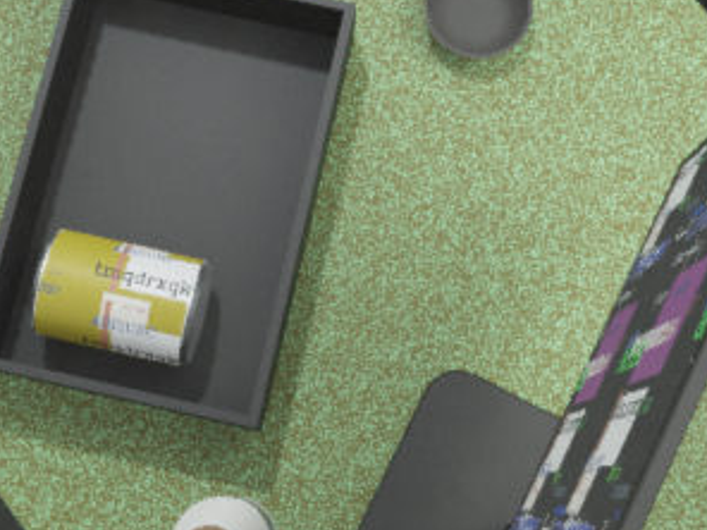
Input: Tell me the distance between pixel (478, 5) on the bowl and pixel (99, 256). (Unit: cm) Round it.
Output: 34 centimeters
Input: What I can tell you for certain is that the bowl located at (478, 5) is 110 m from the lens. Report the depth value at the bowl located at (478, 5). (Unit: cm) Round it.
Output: About 111 centimeters, going by the photo. Is 110 m a typo?
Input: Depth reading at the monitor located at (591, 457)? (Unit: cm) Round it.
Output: 74 centimeters
